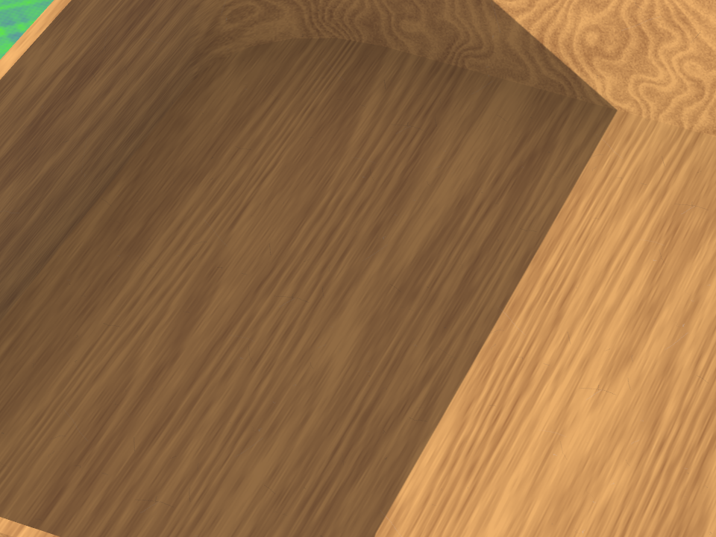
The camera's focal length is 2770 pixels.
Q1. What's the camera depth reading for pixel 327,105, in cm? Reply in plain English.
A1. About 64.1cm.

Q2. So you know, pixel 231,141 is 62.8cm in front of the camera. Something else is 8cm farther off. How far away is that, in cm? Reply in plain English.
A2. It works out to 70.8cm.

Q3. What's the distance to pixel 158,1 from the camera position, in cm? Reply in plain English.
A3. That's 61cm.

